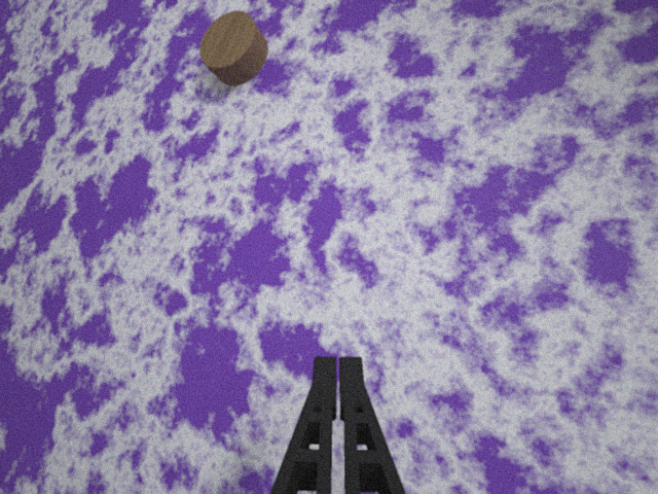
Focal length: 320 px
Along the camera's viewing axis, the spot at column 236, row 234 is 9.2 inches out.
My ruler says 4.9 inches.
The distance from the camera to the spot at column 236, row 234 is 4.9 inches.
